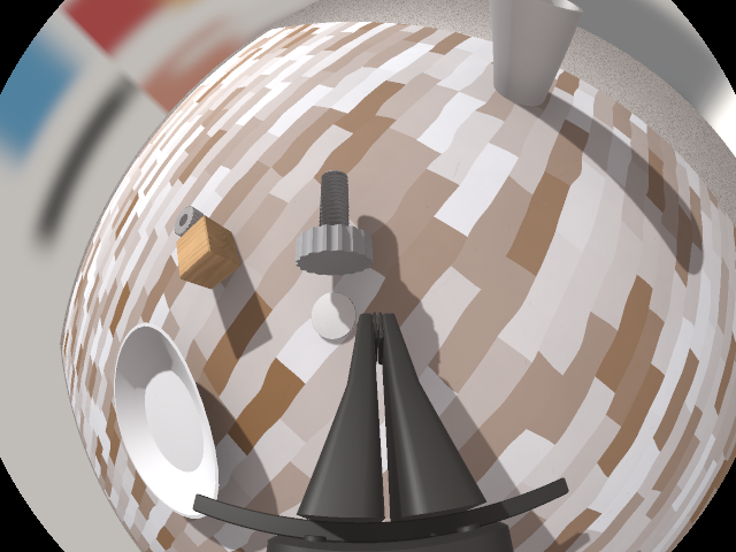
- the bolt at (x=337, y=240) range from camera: 10.8 cm
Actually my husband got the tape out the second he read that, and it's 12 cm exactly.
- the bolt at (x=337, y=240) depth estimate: 12 cm
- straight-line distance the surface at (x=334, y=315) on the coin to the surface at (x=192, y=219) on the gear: 16.4 cm
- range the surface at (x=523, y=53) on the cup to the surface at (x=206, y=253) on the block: 27.4 cm
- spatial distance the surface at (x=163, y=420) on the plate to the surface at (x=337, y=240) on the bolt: 23.8 cm
